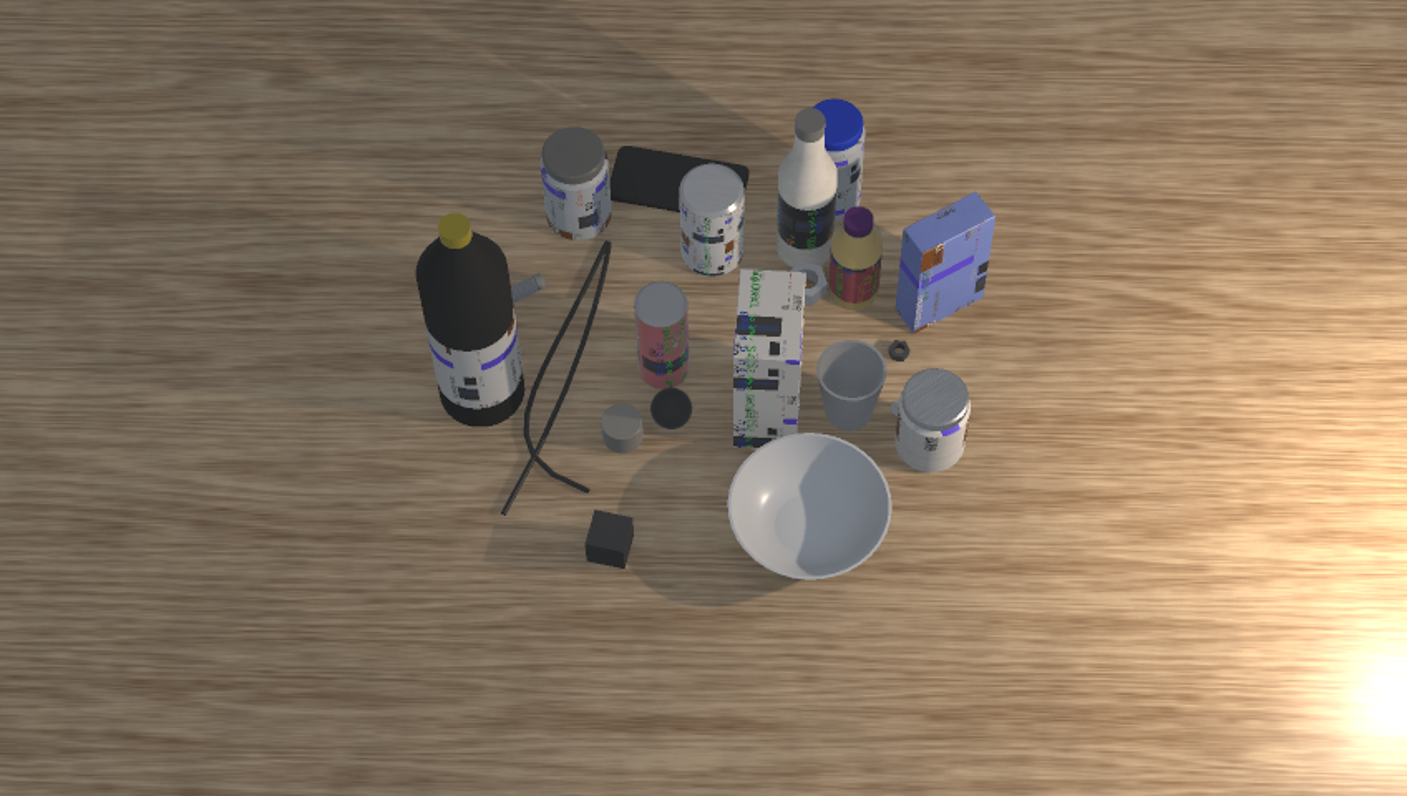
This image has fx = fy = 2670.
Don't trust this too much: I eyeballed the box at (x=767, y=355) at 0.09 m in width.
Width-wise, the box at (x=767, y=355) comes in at 0.06 m.
